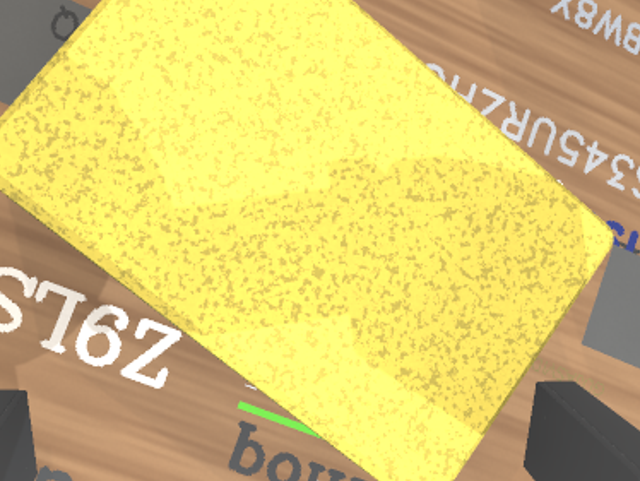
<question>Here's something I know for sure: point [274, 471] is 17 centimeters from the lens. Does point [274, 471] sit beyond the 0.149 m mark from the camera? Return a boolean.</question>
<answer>True</answer>
